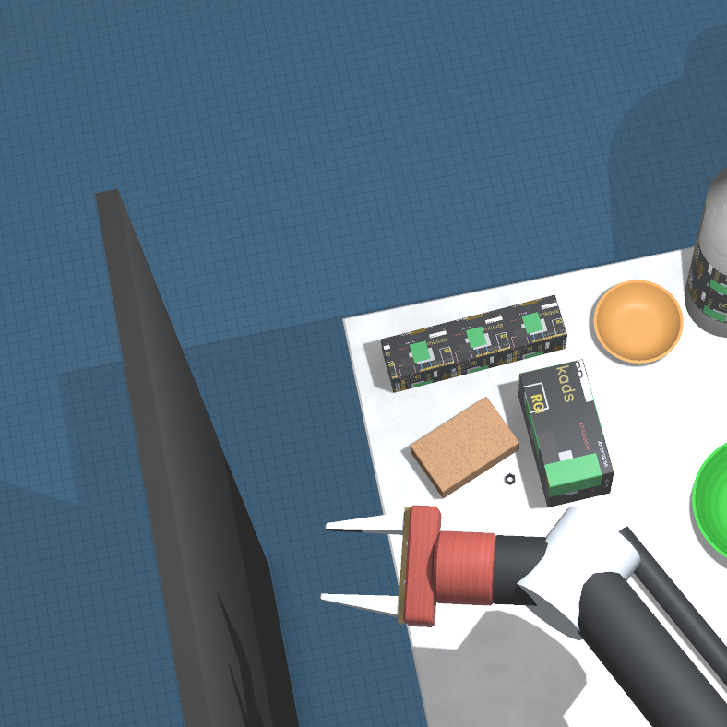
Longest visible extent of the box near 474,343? 0.6 ft
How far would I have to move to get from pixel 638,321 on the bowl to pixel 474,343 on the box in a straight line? 0.6 ft
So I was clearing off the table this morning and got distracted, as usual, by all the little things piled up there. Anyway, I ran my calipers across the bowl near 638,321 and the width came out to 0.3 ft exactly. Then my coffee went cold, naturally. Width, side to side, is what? 0.3 ft
